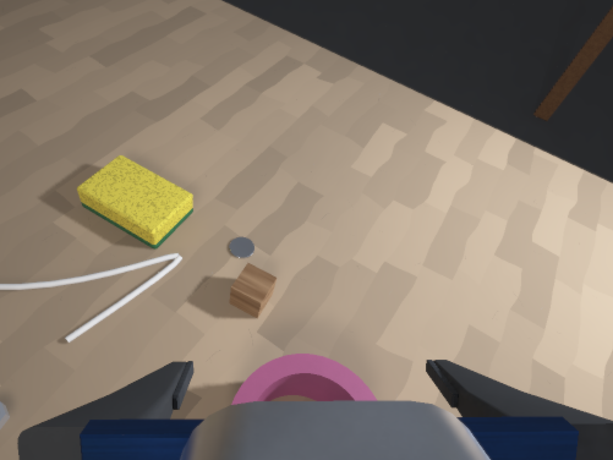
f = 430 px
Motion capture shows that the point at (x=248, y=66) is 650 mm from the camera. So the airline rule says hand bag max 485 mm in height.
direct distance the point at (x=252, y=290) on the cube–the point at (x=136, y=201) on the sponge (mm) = 152
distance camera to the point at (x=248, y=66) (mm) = 650
